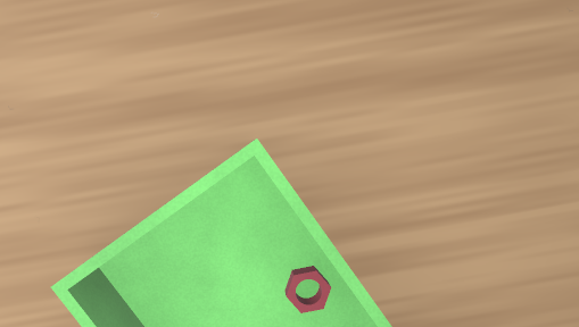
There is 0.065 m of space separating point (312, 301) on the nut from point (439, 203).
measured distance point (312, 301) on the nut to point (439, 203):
0.065 m
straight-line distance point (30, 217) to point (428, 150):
0.162 m
